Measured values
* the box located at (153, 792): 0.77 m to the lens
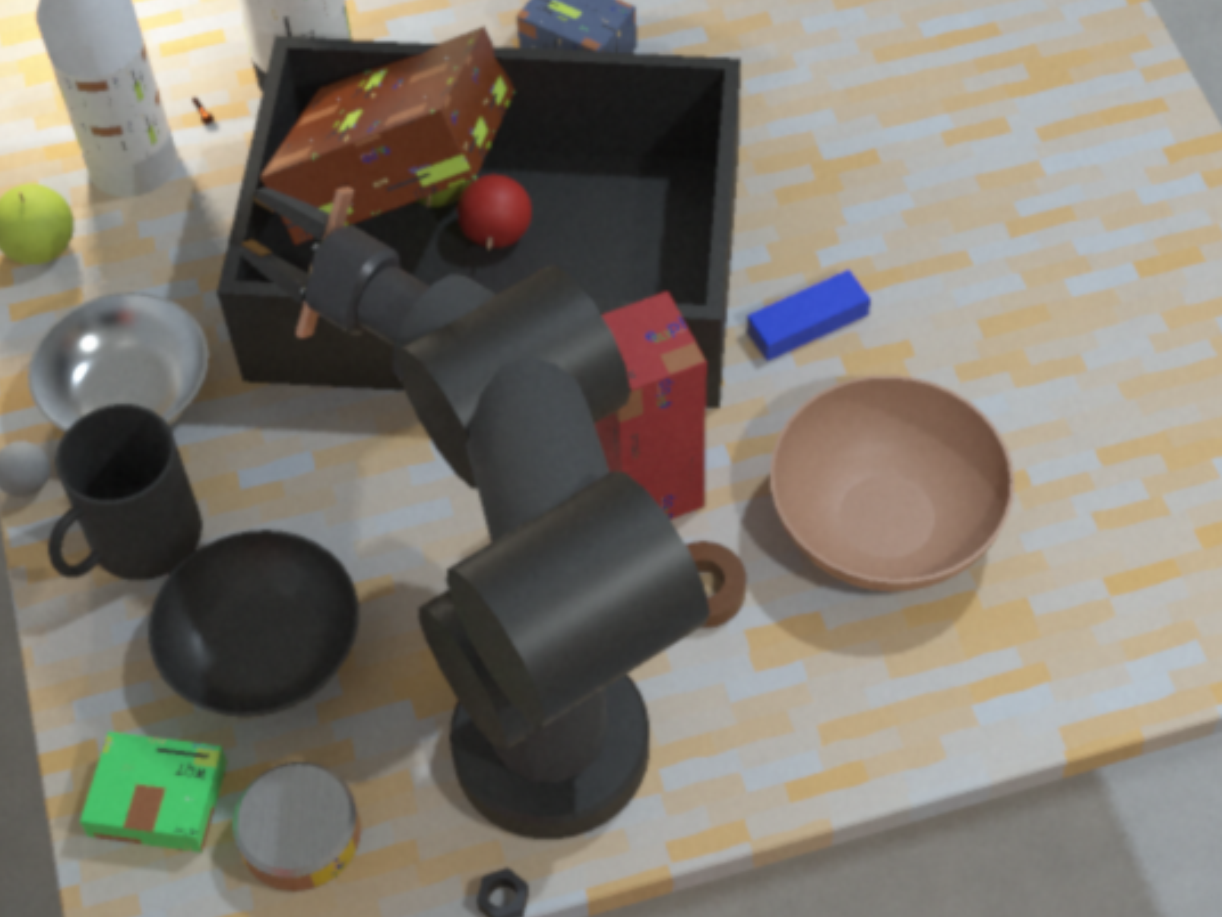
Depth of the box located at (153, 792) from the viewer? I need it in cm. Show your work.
Distance ~ 77.0 cm, as given
Answer: 77.0 cm
